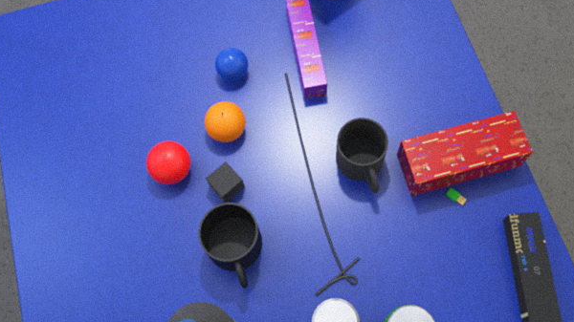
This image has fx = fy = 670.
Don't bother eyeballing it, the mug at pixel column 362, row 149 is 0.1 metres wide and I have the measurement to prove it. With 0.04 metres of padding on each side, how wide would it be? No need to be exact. 0.18 metres
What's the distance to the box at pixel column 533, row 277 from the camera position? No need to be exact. 1.23 metres
